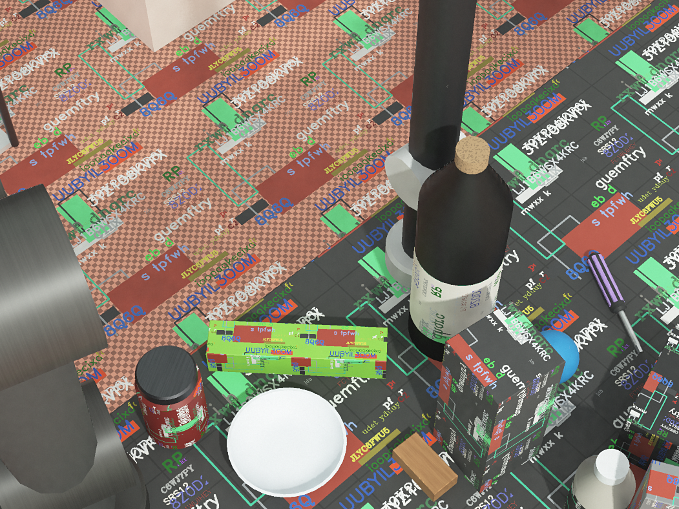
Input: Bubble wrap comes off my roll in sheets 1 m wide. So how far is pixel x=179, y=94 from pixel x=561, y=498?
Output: 1.67 m
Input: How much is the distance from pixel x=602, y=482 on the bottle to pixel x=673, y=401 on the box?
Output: 0.14 m
